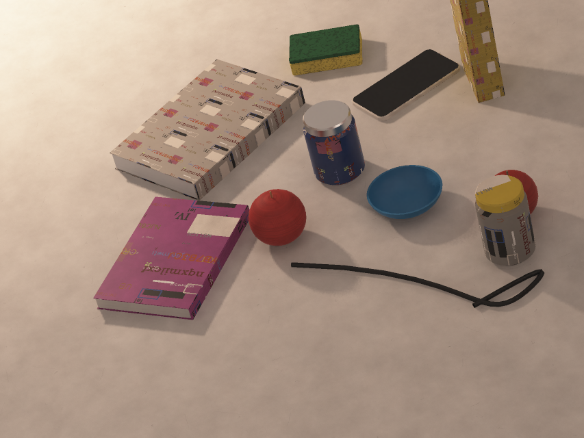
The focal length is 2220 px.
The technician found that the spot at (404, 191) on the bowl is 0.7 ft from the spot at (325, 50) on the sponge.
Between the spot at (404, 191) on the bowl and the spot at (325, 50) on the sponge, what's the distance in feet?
According to the information above, 0.7 ft.
